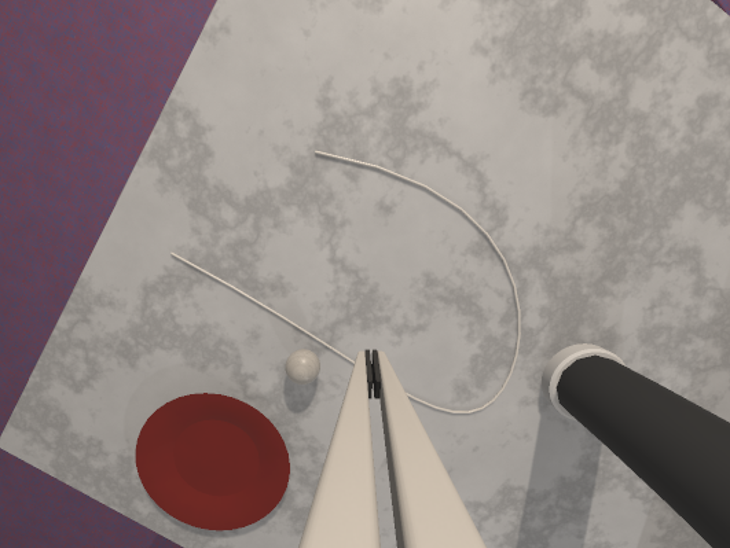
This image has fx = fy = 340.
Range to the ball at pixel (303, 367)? 0.356 m
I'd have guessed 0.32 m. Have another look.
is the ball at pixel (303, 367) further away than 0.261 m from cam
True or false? true
